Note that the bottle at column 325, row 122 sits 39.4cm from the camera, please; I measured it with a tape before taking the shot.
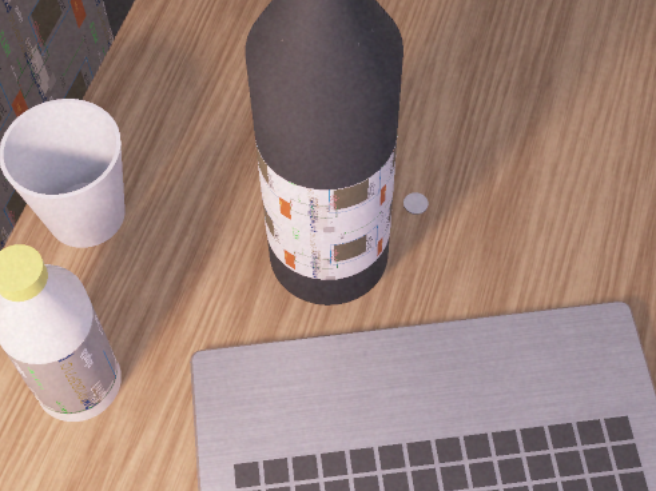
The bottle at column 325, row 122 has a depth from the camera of 39.4cm.
